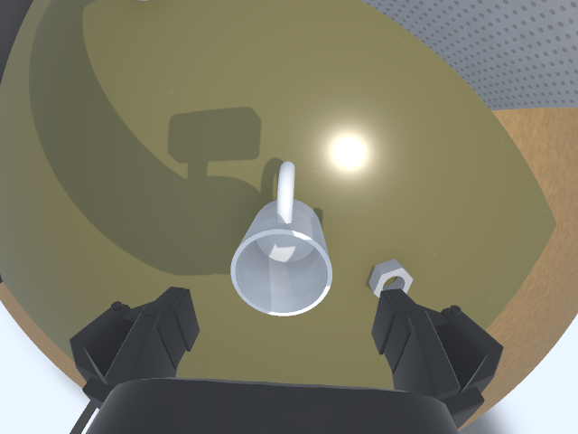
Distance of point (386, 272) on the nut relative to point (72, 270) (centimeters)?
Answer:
roughly 45 centimetres
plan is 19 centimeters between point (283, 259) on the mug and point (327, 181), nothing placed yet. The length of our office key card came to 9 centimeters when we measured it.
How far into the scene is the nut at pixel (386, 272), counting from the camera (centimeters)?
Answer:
roughly 21.1 centimetres
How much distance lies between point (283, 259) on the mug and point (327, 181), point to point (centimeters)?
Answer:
roughly 8.6 centimetres
